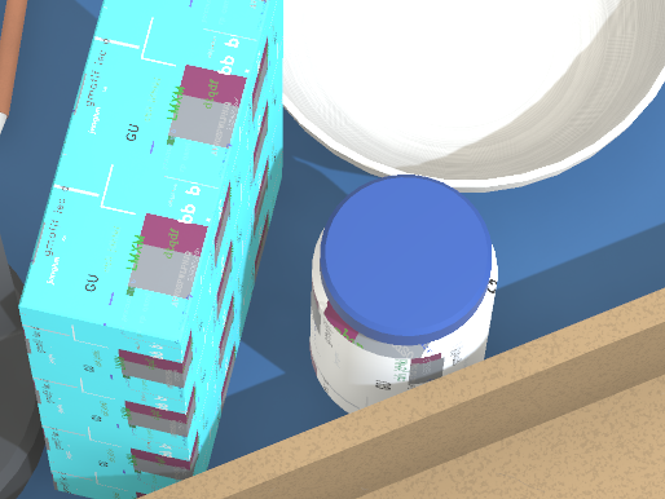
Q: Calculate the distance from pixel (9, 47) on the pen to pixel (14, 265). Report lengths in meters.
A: About 0.09 m
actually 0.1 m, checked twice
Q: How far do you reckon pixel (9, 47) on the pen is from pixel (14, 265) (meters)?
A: 0.1 m
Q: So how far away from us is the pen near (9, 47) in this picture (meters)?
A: About 1.6 m
